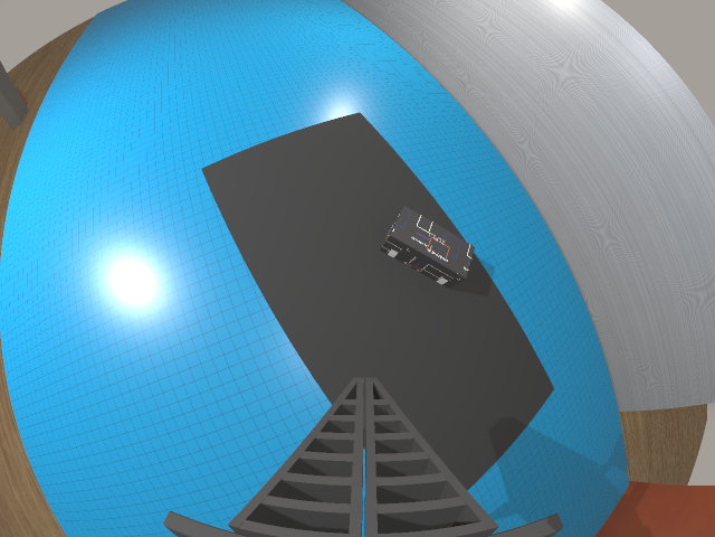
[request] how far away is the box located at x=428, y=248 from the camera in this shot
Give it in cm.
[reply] 25.5 cm
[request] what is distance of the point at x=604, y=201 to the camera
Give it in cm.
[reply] 43.6 cm
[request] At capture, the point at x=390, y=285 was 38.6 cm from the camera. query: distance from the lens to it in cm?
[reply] 38.6 cm
